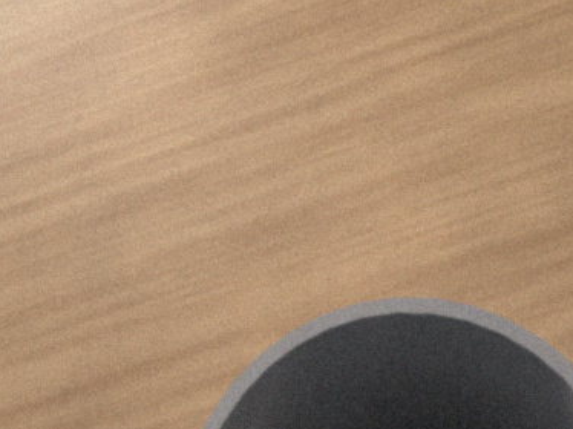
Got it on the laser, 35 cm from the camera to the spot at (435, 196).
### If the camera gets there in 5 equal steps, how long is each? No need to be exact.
7 cm

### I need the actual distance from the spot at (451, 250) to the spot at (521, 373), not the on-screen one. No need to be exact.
approximately 13 cm

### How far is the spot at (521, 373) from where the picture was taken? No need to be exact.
approximately 22 cm

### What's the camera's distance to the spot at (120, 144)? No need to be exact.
approximately 39 cm

